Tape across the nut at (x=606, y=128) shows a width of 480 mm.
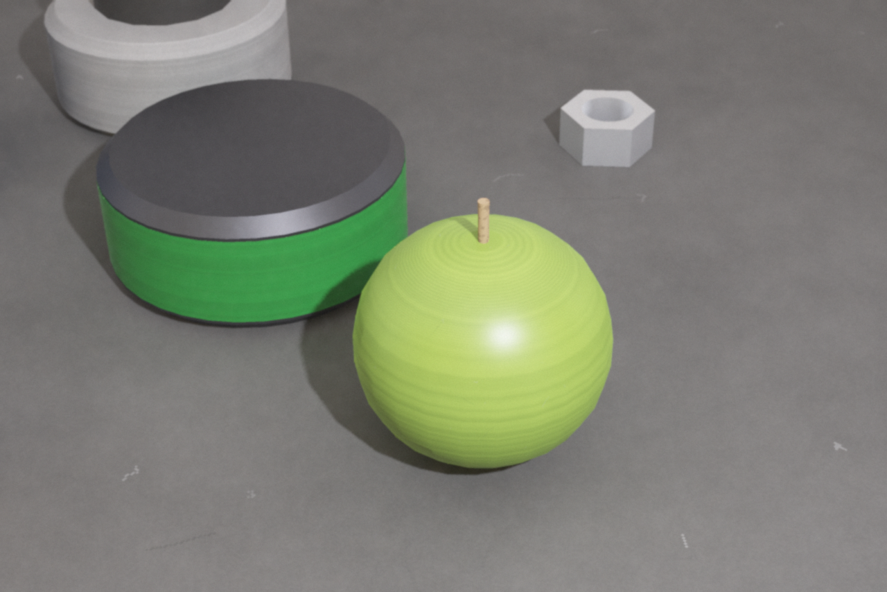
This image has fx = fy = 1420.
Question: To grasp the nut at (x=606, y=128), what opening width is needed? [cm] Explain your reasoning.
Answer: 480 mm can't be right, so I'll go by the picture.
Depth ≈ 45.0 cm
Edge pixels: (559, 127), (653, 130)
Span in the image = sqrt((653 - 559)^2 + (130 - 127)^2) = 94 px
Physical span = depth * span in the image / focal length = 45.0 * 94 / 1420 = 3.0 cm
